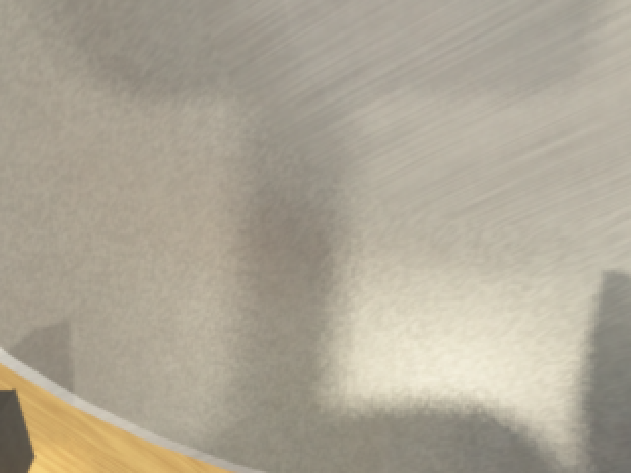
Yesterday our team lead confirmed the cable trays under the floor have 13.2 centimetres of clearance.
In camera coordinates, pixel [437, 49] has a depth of 13.3 centimetres.
